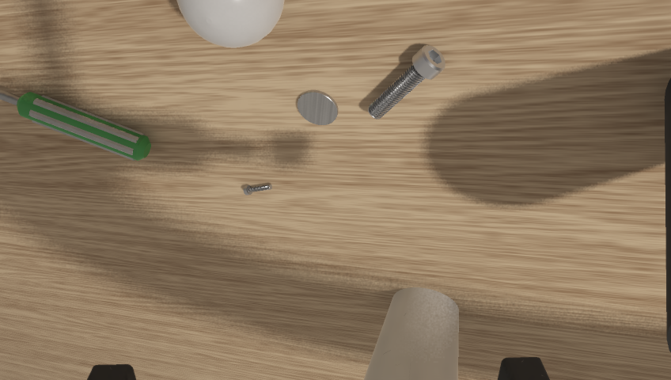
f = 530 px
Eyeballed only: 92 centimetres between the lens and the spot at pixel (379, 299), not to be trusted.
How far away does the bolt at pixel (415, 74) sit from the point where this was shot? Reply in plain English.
Somewhere near 22 centimetres.
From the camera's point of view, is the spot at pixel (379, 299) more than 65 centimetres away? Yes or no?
No.
